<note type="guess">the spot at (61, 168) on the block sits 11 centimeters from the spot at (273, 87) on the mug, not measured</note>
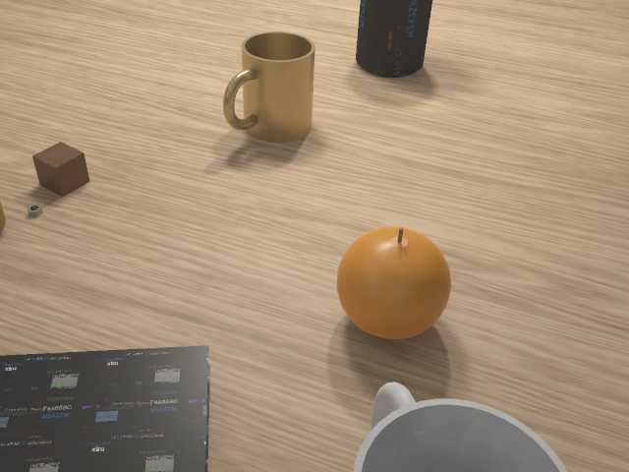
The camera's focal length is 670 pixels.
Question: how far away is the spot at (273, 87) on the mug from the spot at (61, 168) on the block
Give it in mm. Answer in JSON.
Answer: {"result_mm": 192}

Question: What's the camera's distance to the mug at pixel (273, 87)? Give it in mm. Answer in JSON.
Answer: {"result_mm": 594}

